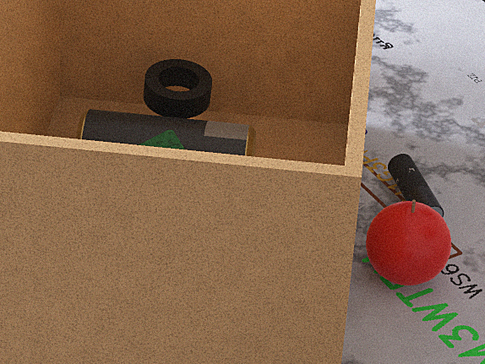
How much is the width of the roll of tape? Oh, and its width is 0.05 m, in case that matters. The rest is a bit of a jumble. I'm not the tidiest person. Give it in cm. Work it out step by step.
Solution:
True size = 5.0 cm (your figure)
No estimate is needed, so the answer is 5.0 cm.
